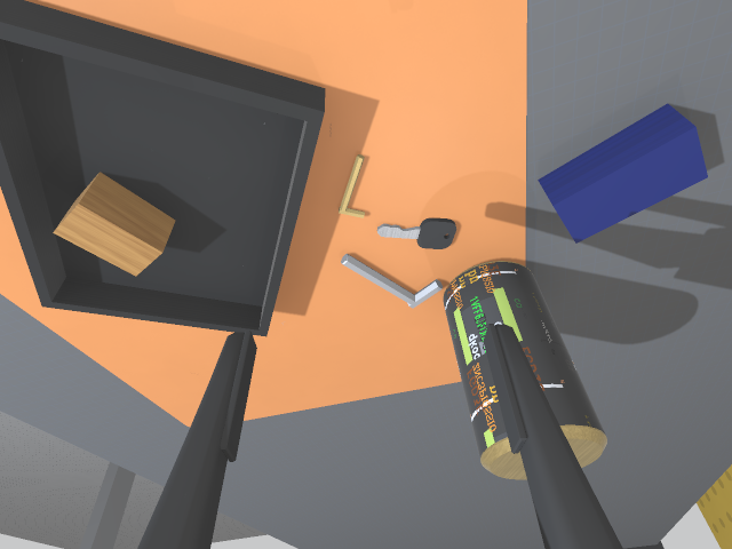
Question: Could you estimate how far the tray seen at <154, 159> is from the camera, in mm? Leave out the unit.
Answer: 216

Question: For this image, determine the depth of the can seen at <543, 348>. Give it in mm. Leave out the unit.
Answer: 236

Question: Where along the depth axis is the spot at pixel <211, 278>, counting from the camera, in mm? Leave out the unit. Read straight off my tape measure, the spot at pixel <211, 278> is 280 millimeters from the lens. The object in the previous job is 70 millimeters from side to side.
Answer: 280

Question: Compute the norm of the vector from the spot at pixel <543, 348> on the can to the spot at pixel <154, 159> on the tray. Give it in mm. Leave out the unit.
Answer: 229

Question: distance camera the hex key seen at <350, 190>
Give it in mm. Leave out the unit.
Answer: 235

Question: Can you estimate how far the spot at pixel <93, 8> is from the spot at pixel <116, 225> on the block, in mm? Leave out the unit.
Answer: 93

